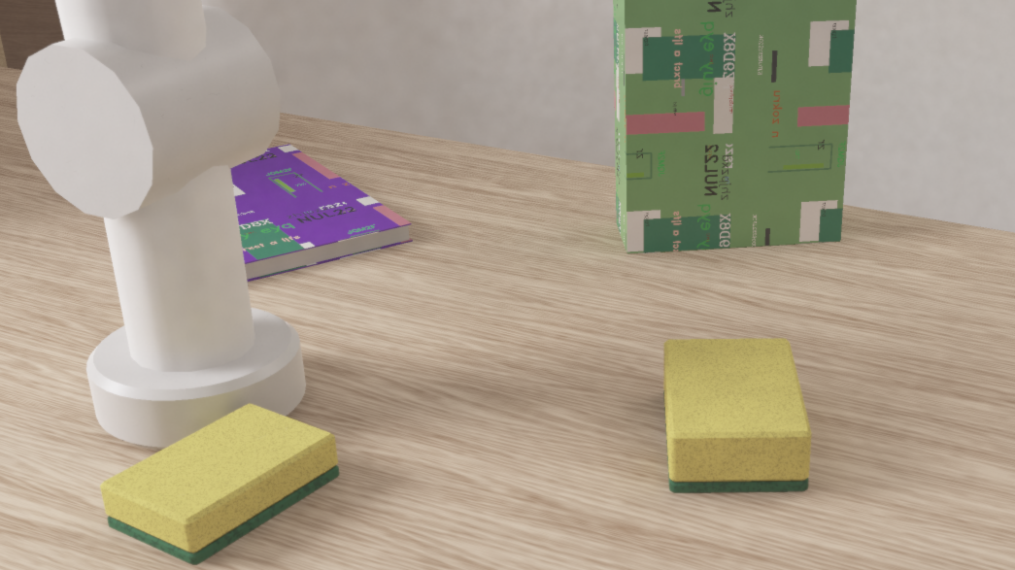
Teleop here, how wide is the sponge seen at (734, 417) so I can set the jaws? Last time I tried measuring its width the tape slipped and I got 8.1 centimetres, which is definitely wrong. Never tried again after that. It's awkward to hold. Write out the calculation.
Distance ≈ 68.1 cm
Edge pixels: (666, 416), (806, 414)
Size in the image = √((806 − 666)² + (416 − 414)²) = 140 px
Focal length ≈ 1410 px
Actual size = distance × size in the image ÷ focal length = 68.1 × 140 ÷ 1410 = 6.8 cm
